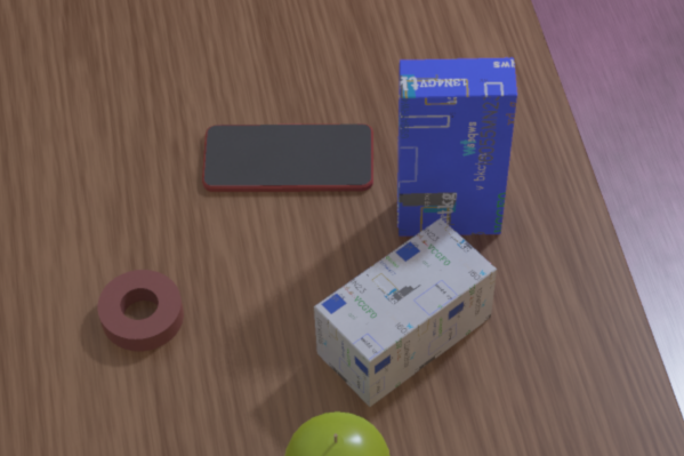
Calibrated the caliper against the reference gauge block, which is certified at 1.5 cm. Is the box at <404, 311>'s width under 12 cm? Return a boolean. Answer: True
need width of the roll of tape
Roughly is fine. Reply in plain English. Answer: The width of the roll of tape is 7 cm.
